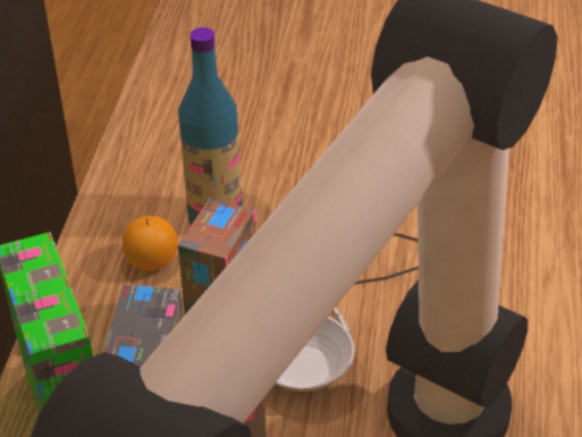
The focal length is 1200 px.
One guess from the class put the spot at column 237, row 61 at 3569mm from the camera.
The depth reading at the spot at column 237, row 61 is 1942mm.
